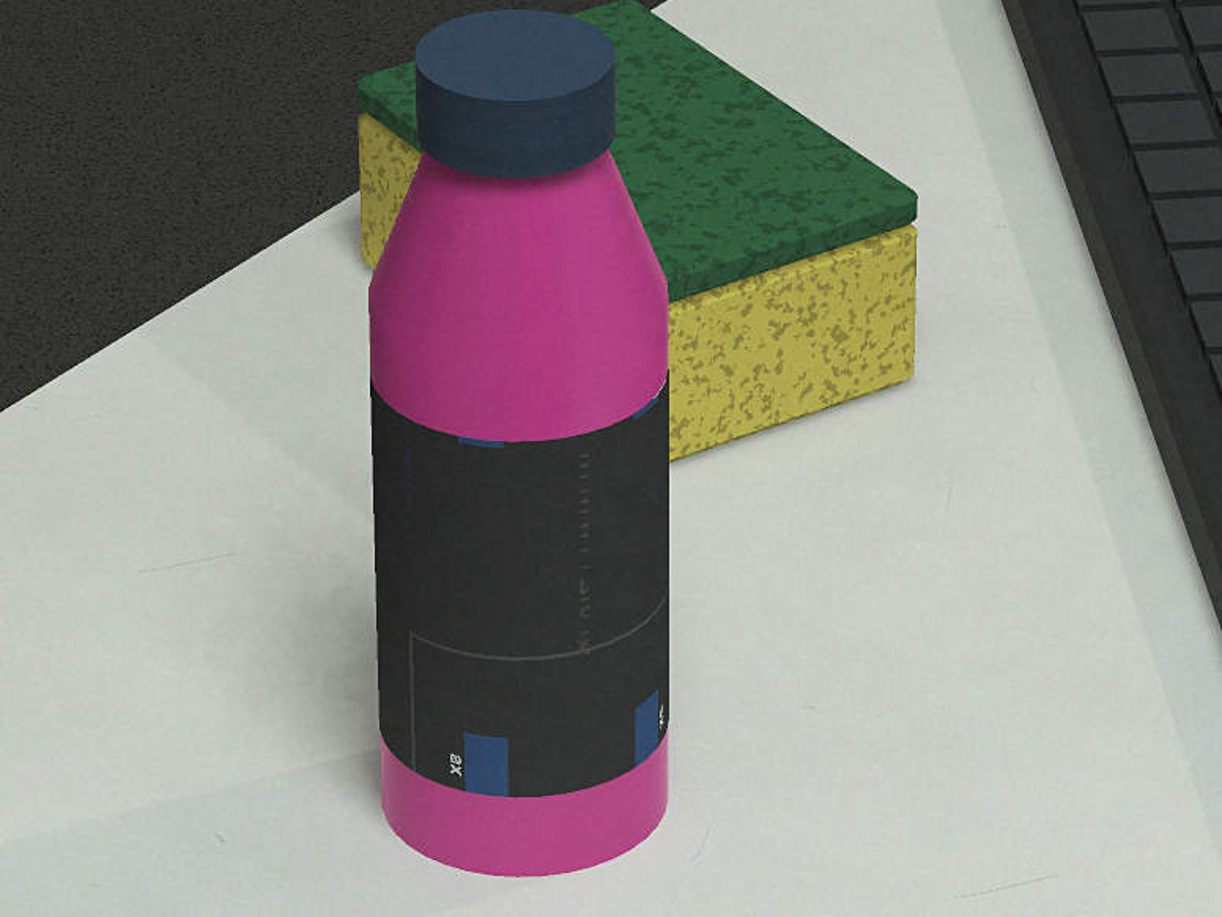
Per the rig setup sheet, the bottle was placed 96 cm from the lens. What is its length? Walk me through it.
Depth ≈ 96.0 cm, as given
Opposite edges: (512, 9), (528, 876)
Span in pixels = √((528 − 512)² + (876 − 9)²) = 867 px
Focal length ≈ 6560 px
Real span = depth × span in pixels ÷ focal length = 96.0 × 867 ÷ 6560 = 12.7 cm
